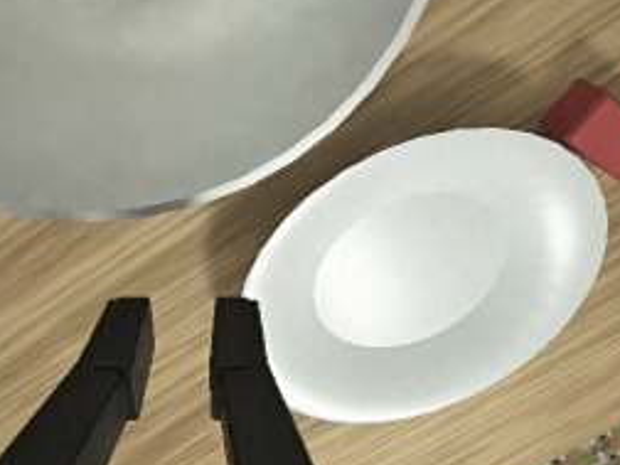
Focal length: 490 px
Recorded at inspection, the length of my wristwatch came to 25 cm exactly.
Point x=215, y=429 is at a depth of 24.5 cm.
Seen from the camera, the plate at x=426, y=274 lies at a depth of 21.2 cm.
